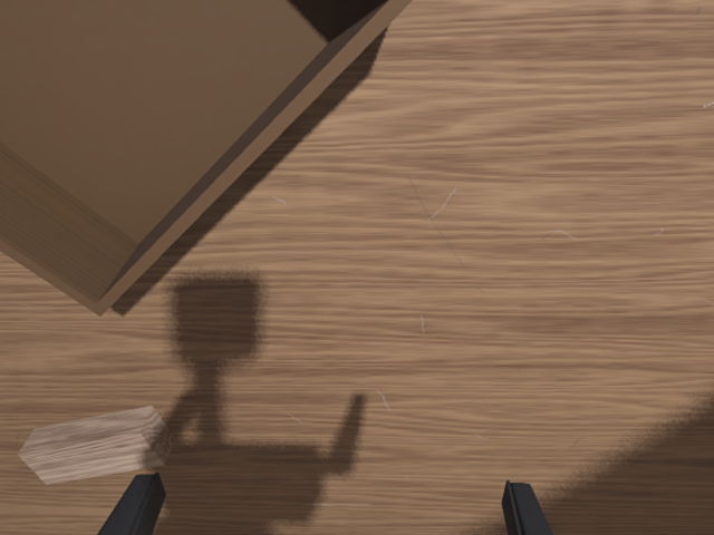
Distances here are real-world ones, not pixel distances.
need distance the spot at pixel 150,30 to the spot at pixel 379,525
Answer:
34.2 cm
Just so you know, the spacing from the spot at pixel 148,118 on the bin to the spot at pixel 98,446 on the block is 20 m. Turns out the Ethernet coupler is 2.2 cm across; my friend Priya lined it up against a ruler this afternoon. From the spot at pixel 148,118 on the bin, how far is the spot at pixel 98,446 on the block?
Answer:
Roughly 20 cm. The 20 m figure must have the wrong number or unit.
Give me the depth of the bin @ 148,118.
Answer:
22.4 cm
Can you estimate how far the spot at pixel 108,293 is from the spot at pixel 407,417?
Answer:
18.6 cm
